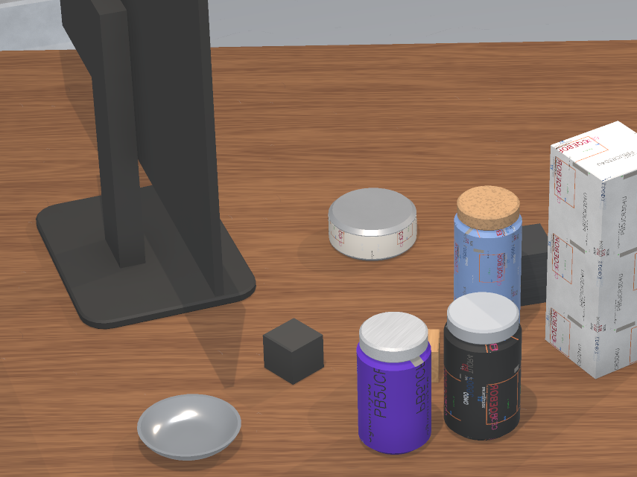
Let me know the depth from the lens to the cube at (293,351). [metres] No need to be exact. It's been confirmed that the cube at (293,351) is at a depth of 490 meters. 490 meters can't be right. It looks like about 2.2 meters.
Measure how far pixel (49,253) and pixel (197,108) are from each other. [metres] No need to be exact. 0.4 meters
